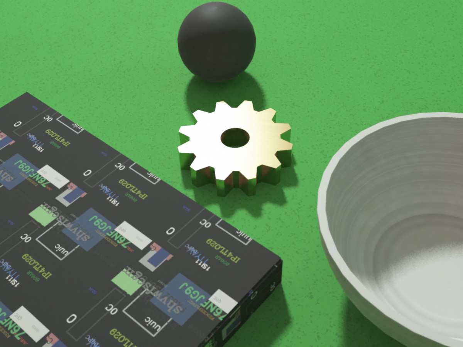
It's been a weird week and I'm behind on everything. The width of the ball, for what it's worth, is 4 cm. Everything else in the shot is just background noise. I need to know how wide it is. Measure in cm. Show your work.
True span ≈ 4.0 cm (from the question)
So the width is 4.0 cm.
